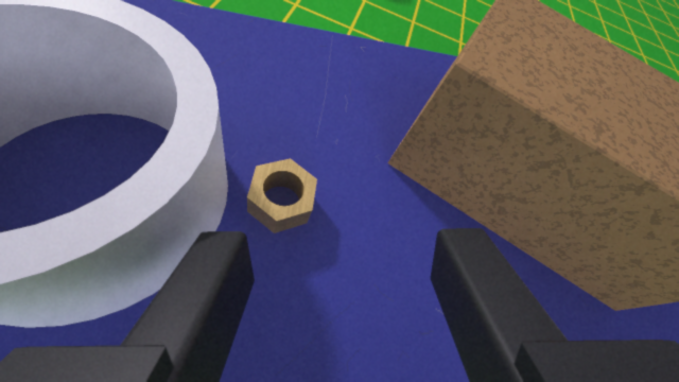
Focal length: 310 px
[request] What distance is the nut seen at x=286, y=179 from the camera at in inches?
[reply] 5.3 inches
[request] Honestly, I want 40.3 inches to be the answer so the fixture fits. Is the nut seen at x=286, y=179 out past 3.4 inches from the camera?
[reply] yes
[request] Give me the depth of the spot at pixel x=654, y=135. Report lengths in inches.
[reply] 4.6 inches
